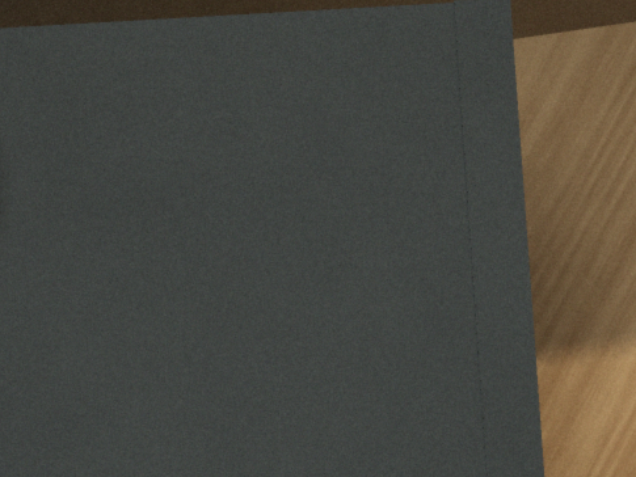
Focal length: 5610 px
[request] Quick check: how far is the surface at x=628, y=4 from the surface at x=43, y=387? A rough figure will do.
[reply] 0.7 metres.
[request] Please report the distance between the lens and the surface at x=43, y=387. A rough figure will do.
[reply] 1.6 metres.
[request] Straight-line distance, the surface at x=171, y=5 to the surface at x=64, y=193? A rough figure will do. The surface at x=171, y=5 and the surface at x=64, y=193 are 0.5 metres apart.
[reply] 0.5 metres.
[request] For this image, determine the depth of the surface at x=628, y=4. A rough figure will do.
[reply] 2.2 metres.
